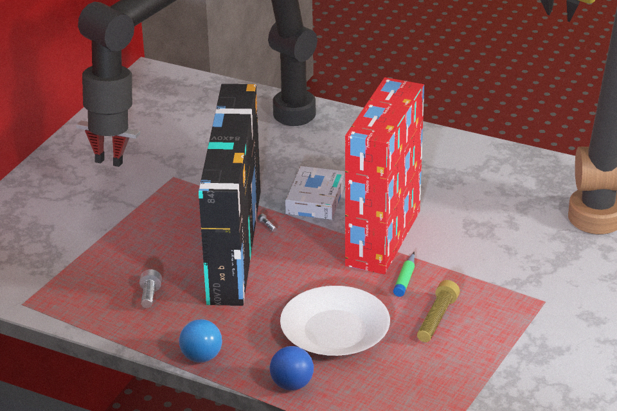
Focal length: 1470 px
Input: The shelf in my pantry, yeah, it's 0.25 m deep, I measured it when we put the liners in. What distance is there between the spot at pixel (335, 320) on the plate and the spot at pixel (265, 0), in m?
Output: 1.62 m
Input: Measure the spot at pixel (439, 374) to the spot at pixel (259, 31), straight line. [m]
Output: 1.72 m
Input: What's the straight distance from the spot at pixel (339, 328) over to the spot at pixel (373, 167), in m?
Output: 0.22 m
